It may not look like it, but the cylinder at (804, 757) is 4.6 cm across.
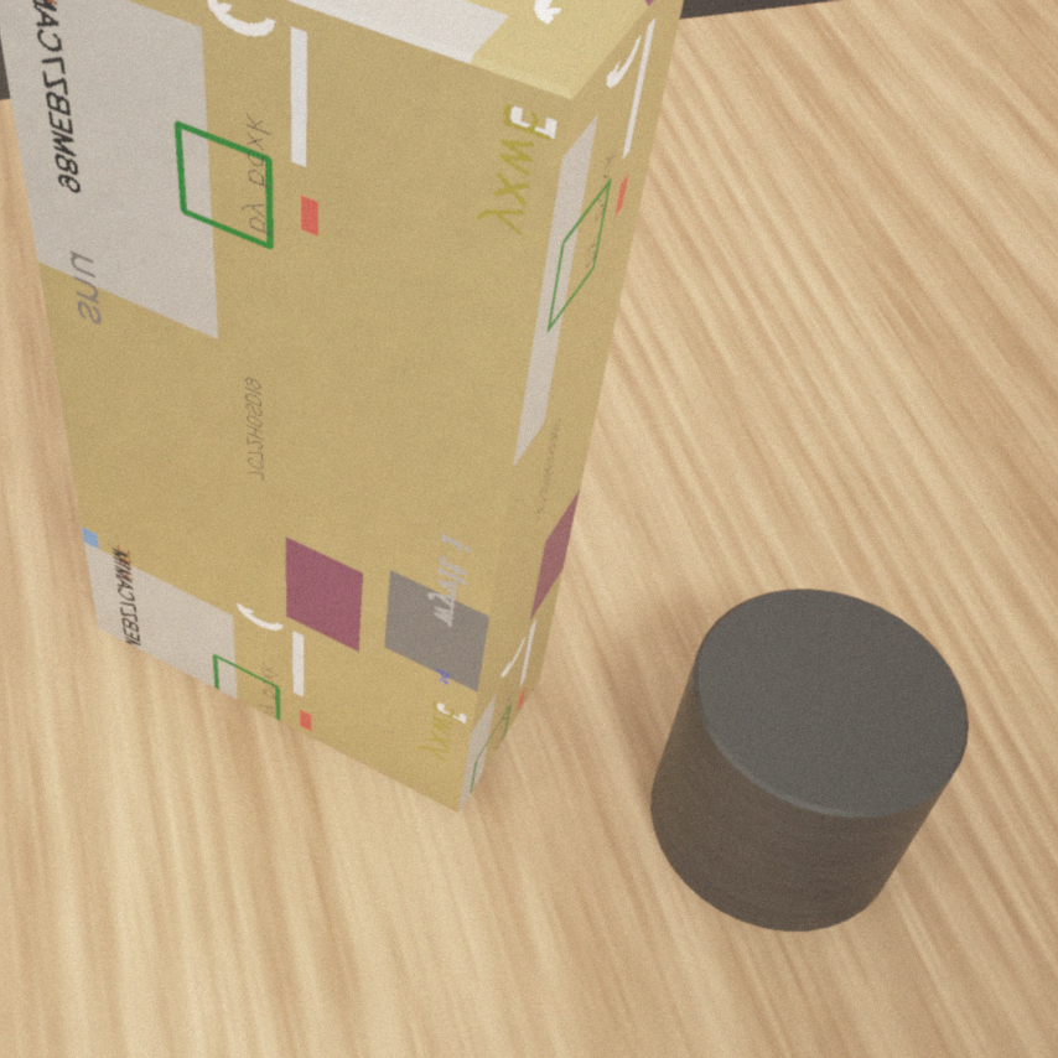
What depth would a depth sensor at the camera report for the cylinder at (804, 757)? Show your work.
Actual size ≈ 4.6 cm (from the question)
Edge pixels: (686, 687), (917, 831)
Apparent size = √((917 − 686)² + (831 − 687)²) = 272 px
Focal length ≈ 1590 px
Depth = focal length × actual size ÷ apparent size = 1590 × 4.6 ÷ 272 = 26.9 cm
